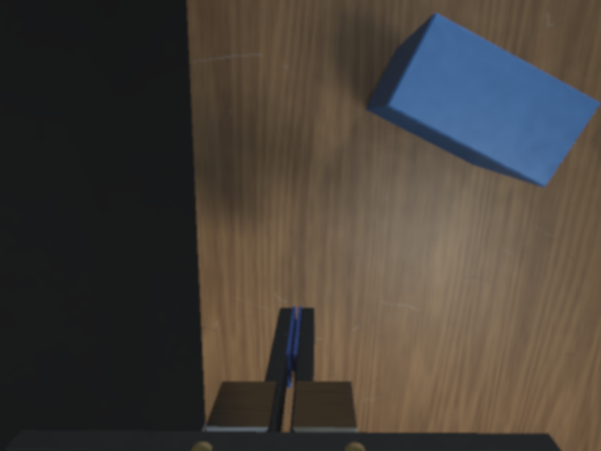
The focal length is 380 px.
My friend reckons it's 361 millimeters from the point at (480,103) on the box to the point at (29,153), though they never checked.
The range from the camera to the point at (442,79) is 137 millimeters.
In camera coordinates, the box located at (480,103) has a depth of 139 millimeters.
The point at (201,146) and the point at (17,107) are 322 millimeters apart.
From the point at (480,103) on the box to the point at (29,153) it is 475 millimeters.
